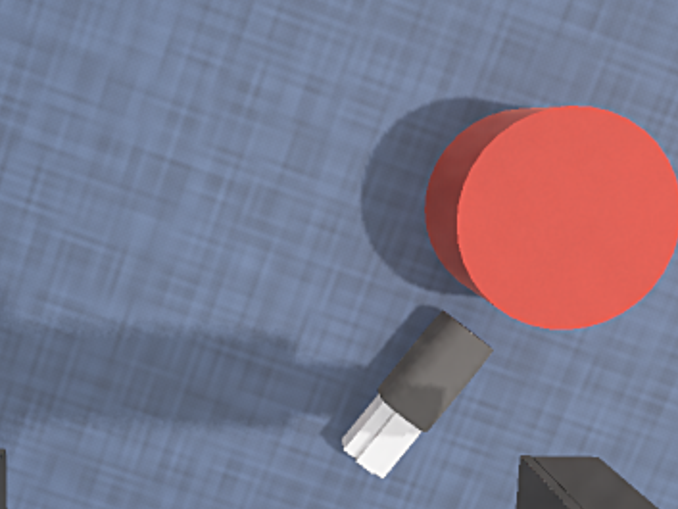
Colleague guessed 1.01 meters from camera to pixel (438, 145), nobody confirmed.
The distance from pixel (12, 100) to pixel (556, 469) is 0.14 meters.
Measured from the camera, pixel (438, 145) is 0.22 meters away.
